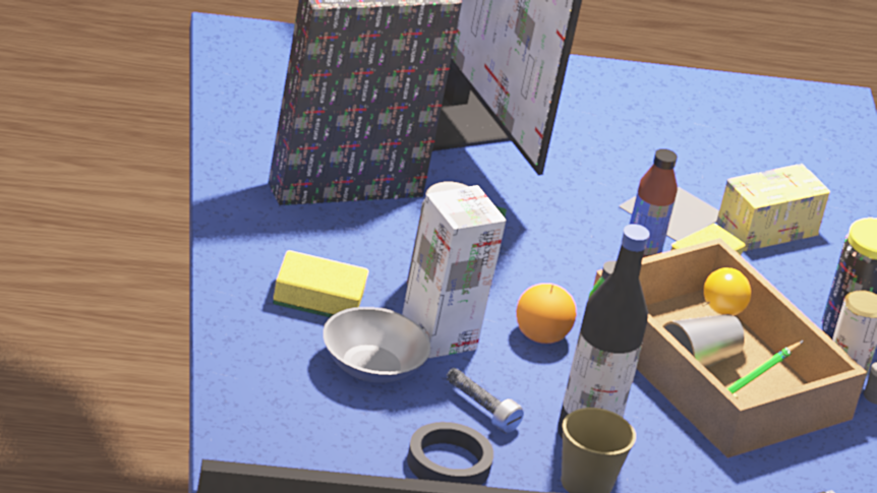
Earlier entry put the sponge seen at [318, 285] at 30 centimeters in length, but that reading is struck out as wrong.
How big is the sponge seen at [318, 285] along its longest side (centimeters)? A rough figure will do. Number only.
11
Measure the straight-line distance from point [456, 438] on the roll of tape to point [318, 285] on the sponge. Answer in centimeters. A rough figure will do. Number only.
29
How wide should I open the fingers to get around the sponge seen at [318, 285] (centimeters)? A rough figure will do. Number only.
7
